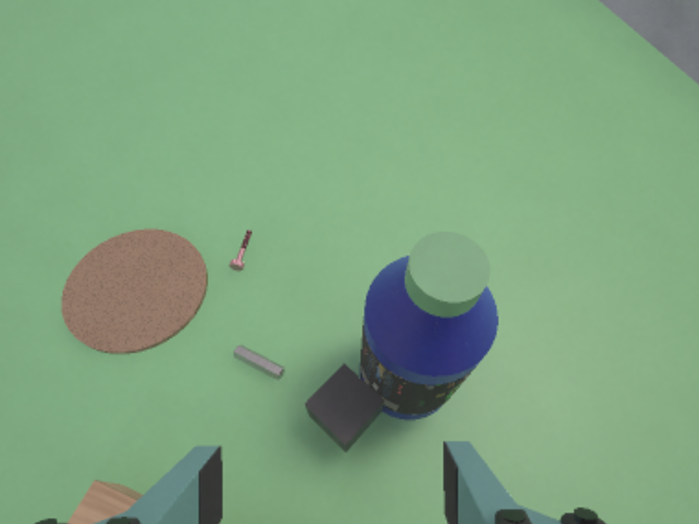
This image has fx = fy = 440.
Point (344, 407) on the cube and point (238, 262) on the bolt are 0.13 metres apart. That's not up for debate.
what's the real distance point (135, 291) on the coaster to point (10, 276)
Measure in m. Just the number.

0.09

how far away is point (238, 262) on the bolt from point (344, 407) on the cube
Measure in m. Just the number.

0.13

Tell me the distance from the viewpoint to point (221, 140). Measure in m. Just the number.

0.38

